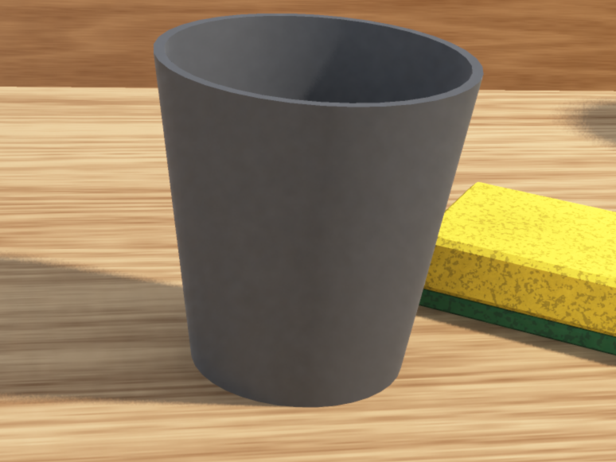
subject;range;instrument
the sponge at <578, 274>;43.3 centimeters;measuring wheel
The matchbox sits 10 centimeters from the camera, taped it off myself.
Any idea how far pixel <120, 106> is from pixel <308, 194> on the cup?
about 28.9 centimeters
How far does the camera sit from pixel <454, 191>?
about 56.1 centimeters
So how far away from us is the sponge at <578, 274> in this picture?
43.3 centimeters
